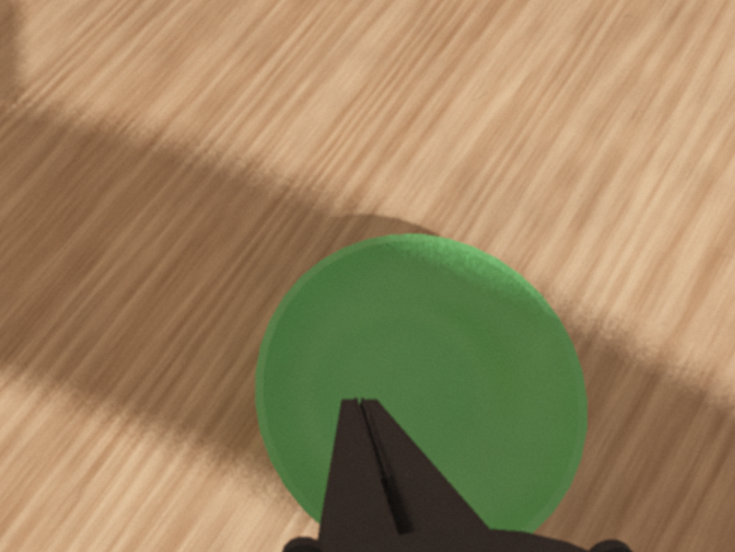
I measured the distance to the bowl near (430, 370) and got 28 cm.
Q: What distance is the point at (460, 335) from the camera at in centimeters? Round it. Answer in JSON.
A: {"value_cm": 29}
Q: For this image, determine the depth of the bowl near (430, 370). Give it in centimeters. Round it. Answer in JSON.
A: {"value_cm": 28}
